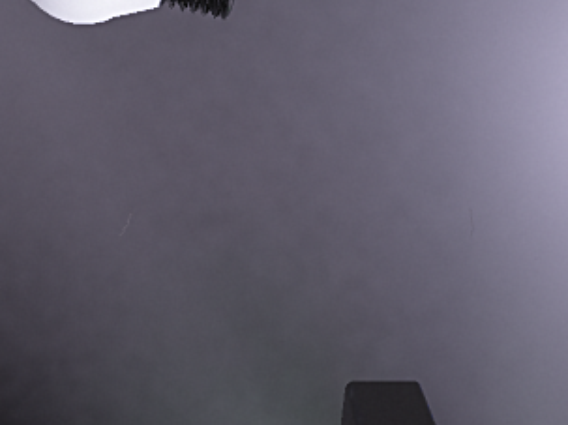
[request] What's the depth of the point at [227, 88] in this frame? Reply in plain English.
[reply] The camera is 13.1 inches from the point at [227, 88].
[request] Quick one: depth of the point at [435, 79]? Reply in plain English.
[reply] I'd estimate 13.5 inches.
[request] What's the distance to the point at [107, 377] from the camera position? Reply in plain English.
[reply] The depth is 16.4 inches.
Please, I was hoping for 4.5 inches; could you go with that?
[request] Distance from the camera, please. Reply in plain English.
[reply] Its depth is about 16.4 inches.
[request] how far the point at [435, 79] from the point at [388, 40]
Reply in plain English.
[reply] Approximately 1.1 inches.
